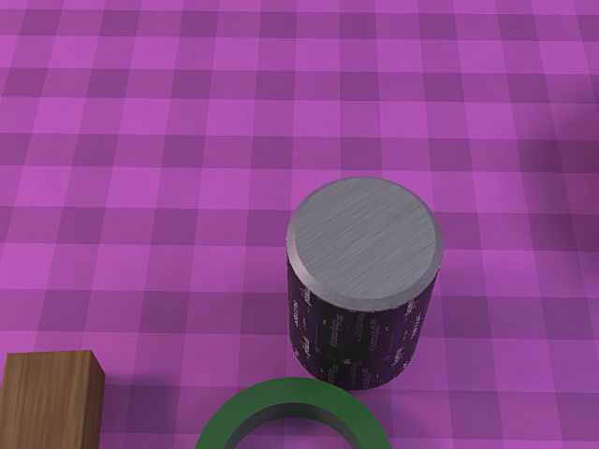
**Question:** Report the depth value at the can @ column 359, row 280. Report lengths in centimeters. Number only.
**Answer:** 36

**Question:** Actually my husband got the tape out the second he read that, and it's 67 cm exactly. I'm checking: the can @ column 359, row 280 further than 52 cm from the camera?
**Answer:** yes

